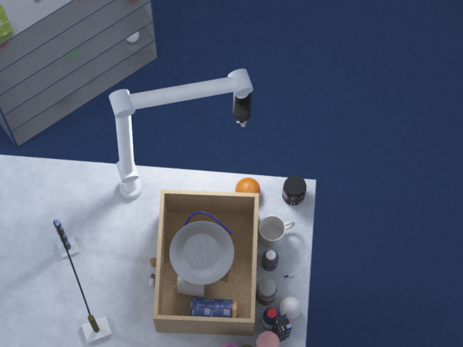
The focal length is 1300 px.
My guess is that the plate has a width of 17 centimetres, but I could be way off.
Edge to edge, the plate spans 20 centimetres.
